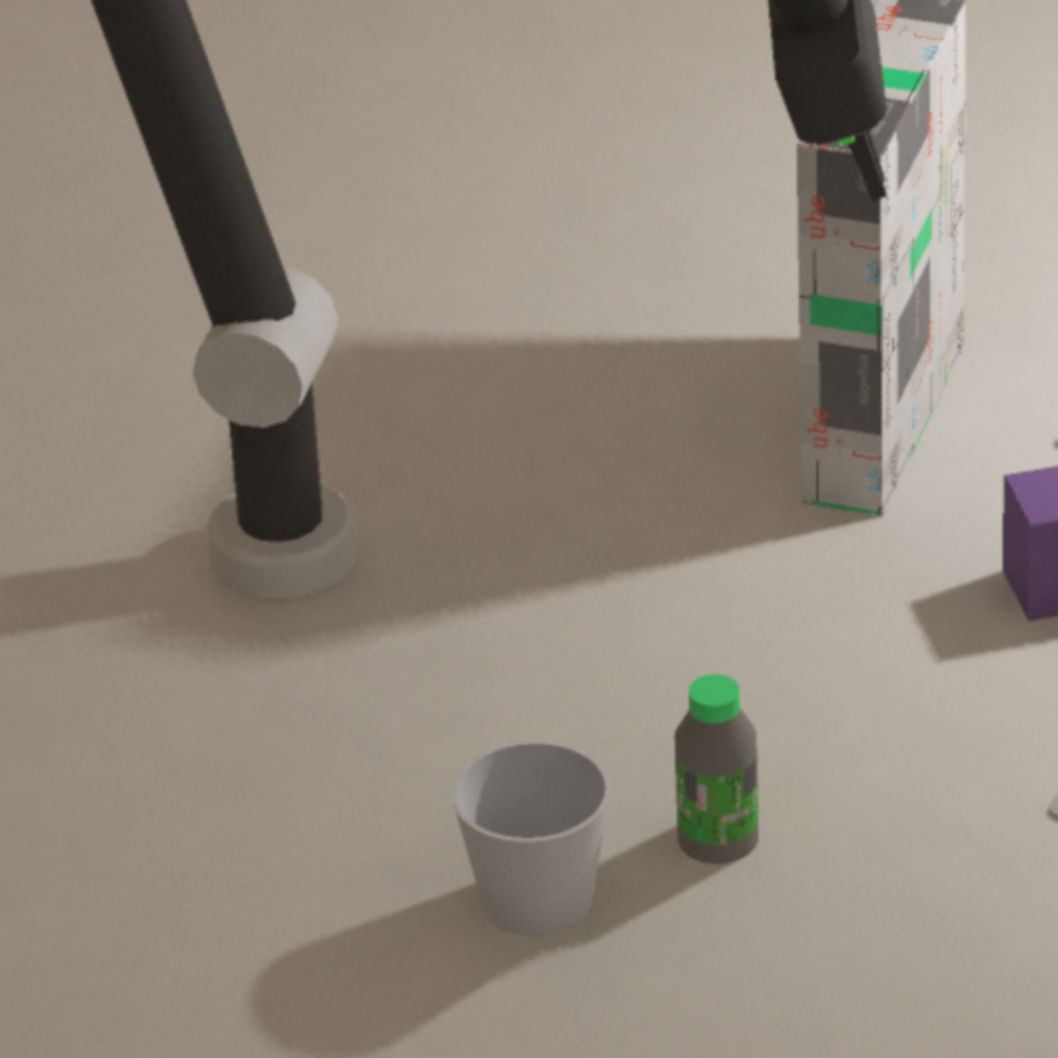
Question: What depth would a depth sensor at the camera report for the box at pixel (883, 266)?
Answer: about 3.27 m

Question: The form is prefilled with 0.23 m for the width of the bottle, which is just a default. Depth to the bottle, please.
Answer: about 3.04 m

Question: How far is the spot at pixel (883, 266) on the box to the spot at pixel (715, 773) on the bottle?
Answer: about 0.38 m

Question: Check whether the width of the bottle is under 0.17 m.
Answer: yes

